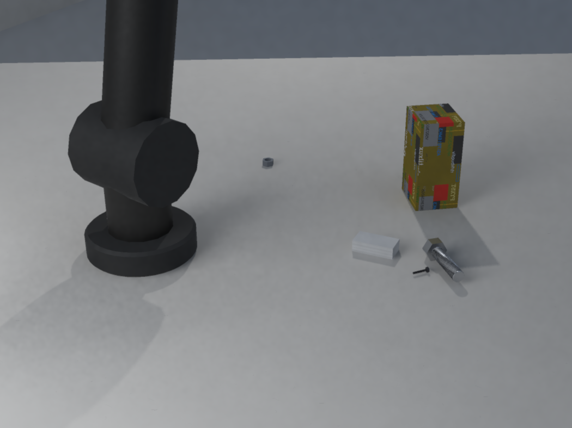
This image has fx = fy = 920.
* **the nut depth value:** 141.5 centimetres.
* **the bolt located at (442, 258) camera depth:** 113.6 centimetres.
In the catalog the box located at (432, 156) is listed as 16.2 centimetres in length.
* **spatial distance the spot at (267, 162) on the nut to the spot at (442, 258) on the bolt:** 42.2 centimetres.
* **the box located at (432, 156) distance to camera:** 137.6 centimetres.
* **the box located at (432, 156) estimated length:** 16.2 centimetres.
